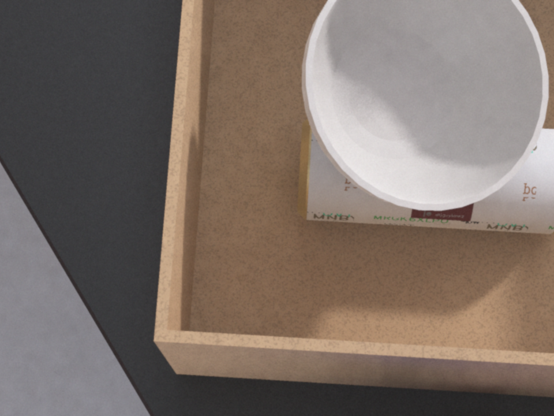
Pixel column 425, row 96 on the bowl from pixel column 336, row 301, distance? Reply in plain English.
The direct distance between pixel column 425, row 96 on the bowl and pixel column 336, row 301 works out to 11.7 centimetres.

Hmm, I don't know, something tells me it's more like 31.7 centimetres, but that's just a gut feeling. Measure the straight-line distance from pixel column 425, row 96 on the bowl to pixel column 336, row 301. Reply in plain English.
The distance from pixel column 425, row 96 on the bowl to pixel column 336, row 301 is 11.7 centimetres.

